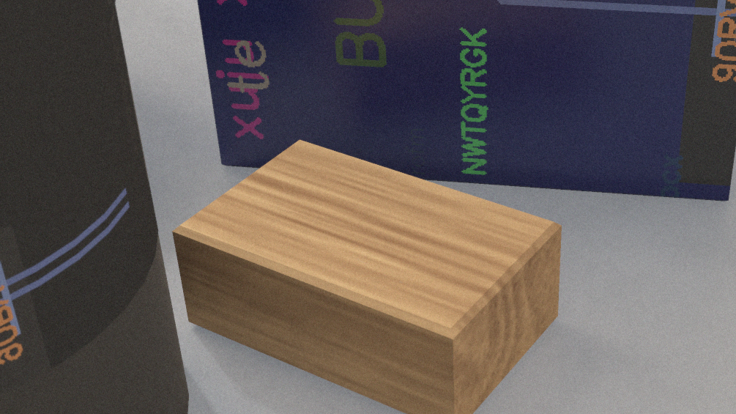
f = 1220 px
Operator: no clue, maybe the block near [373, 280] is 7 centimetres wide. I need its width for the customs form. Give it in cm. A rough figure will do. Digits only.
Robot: 5
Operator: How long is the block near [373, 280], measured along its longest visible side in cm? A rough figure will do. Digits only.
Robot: 7
